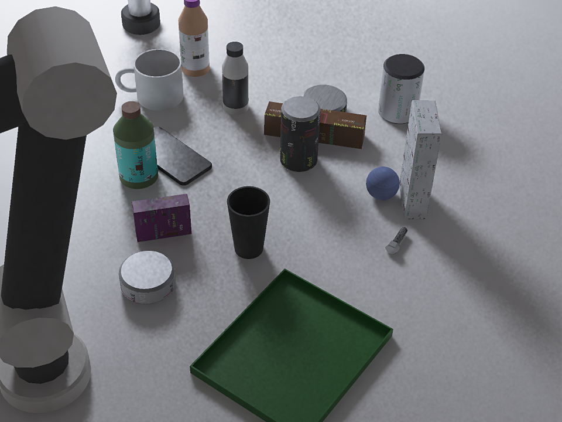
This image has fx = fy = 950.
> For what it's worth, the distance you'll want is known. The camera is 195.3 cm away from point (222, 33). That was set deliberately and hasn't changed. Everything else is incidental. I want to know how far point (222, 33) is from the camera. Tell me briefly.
Point (222, 33) sits 195.3 cm from the camera.
